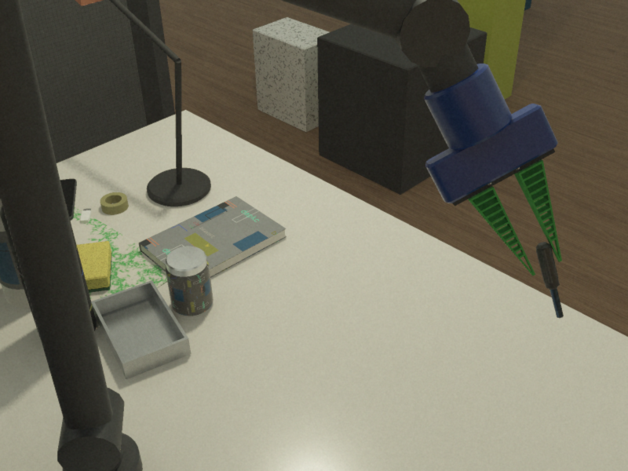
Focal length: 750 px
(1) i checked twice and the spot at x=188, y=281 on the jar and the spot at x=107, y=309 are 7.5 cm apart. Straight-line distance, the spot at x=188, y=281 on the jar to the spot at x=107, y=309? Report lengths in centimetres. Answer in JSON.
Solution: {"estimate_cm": 7.5}
